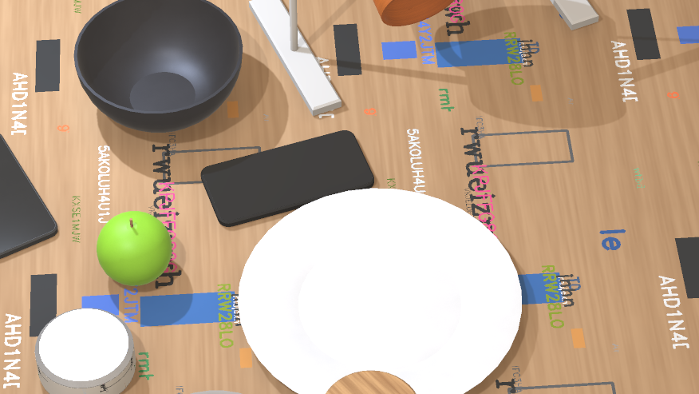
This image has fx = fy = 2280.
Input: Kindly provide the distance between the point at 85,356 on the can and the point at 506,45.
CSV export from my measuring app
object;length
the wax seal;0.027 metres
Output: approx. 0.55 metres
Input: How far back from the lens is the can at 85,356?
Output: approx. 1.95 metres
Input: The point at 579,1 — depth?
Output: approx. 2.26 metres
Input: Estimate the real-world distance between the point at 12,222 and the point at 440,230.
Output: approx. 0.39 metres
